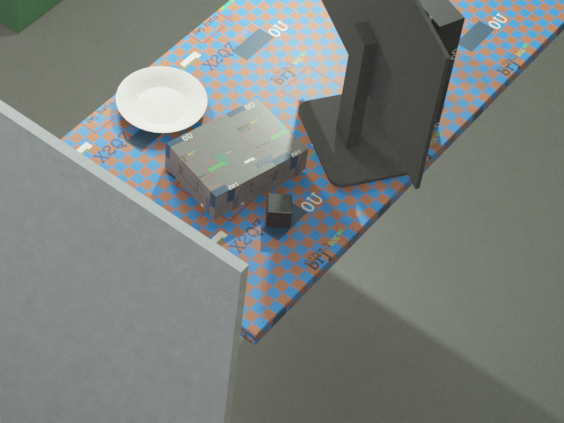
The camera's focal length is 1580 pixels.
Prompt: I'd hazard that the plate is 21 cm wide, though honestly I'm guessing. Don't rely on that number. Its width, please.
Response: 17 cm.

